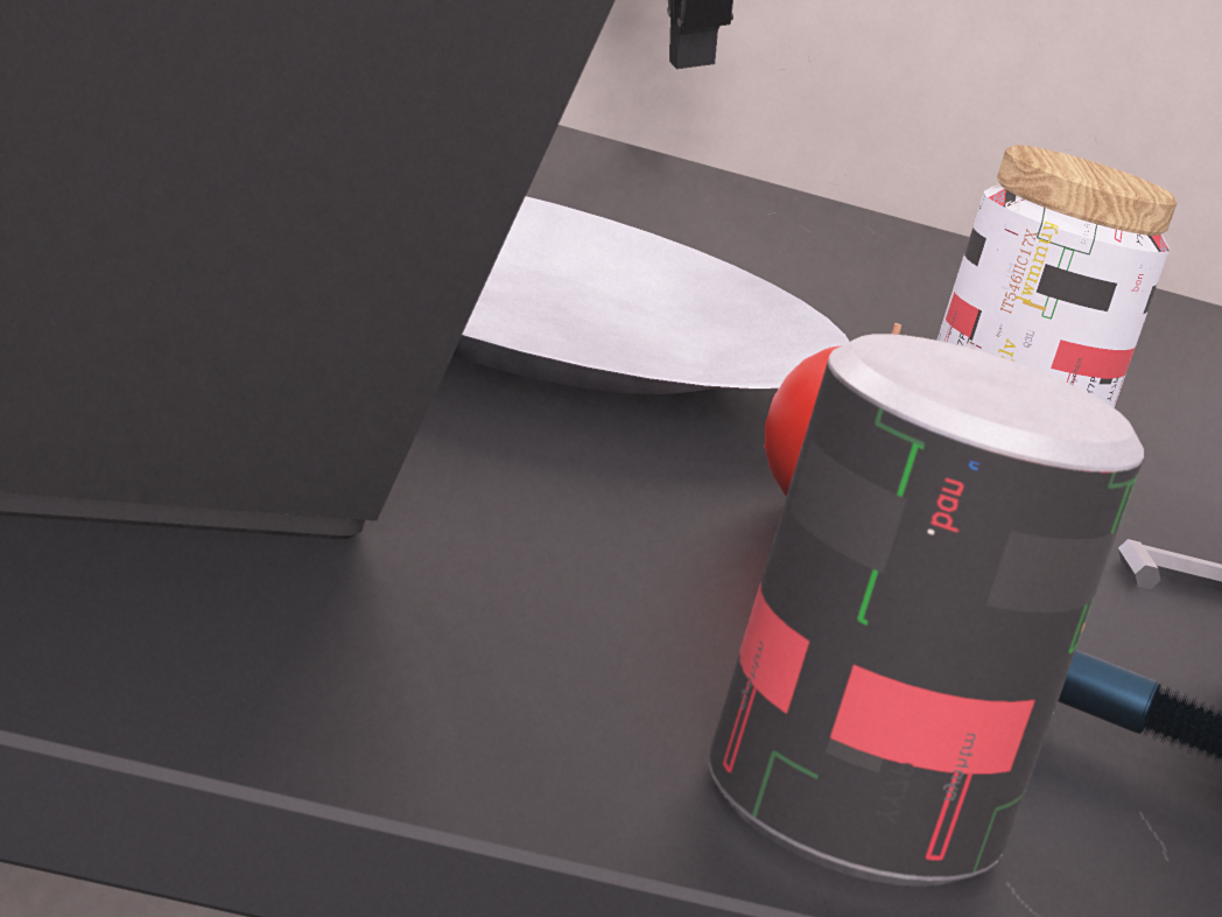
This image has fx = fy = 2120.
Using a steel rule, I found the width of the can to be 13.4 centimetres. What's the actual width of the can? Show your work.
Physical size = 13.4 cm (given)
No estimate is needed, so the answer is 13.4 cm.
